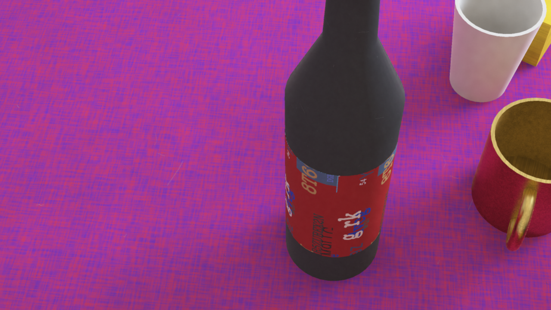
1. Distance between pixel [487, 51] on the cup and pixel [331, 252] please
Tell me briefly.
About 0.224 m.
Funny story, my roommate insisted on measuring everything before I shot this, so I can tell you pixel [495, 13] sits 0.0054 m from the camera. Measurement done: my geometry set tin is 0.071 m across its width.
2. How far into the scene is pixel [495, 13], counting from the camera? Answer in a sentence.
0.0054 m can't be right. It looks like about 0.717 m.
